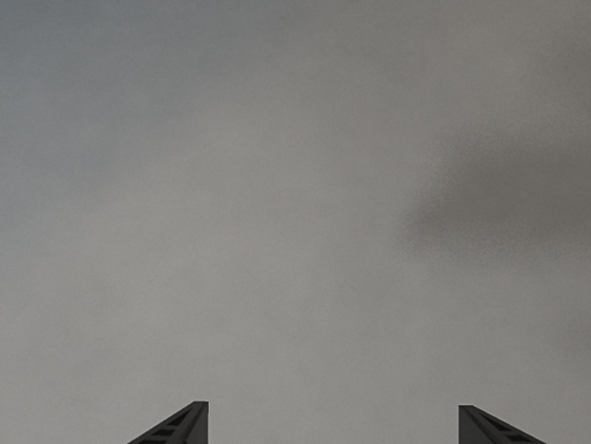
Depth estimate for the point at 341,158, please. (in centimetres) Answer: ~50.8cm
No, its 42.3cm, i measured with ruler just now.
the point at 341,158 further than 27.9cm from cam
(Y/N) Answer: Y
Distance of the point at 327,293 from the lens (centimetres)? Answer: ~35.8cm
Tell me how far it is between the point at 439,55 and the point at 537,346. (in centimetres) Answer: ~30.6cm
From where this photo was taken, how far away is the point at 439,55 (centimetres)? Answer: ~49.3cm
